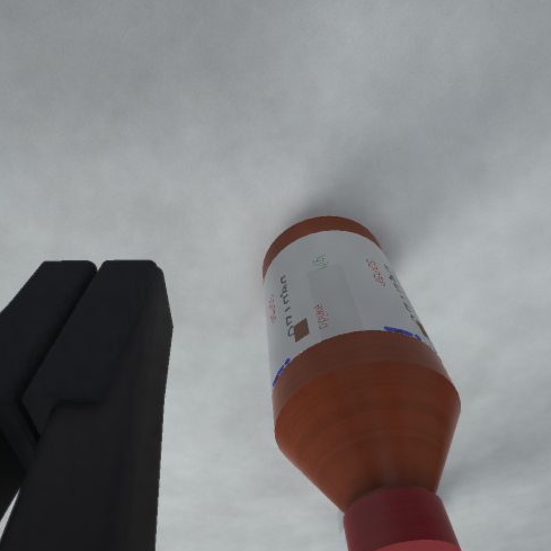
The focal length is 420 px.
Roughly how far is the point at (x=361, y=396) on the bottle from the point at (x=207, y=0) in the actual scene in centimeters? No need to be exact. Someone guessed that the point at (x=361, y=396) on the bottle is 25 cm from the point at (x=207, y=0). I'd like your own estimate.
15

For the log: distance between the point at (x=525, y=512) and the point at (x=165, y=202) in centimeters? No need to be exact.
45

